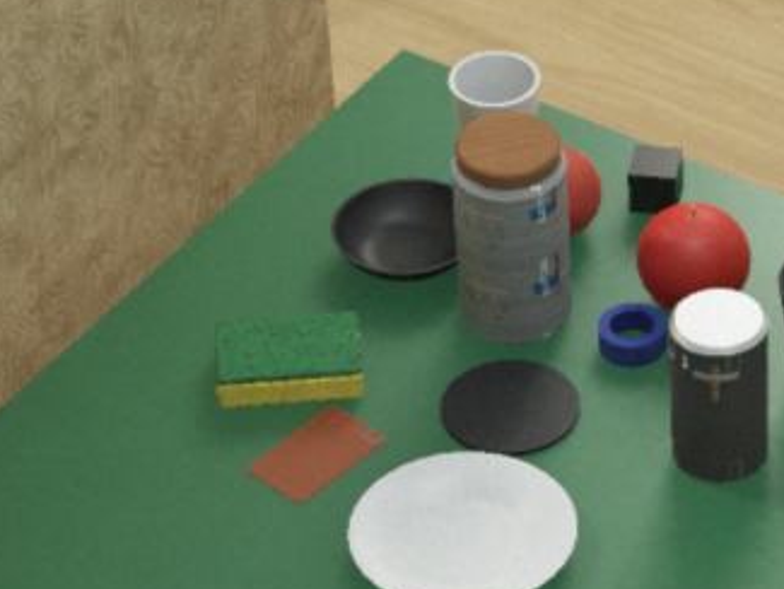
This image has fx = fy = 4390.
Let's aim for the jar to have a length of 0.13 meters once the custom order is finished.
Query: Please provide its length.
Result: approx. 0.16 meters
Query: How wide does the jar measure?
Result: approx. 0.08 meters
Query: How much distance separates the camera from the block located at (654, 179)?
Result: approx. 3.16 meters
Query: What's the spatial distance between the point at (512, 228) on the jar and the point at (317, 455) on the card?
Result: approx. 0.2 meters
